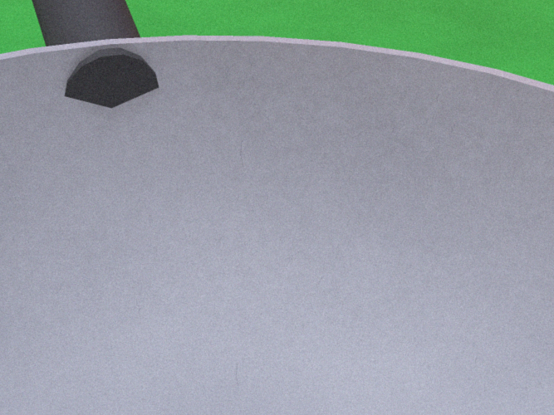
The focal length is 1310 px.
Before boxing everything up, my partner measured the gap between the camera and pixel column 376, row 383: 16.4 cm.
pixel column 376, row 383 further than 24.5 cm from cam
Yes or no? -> No
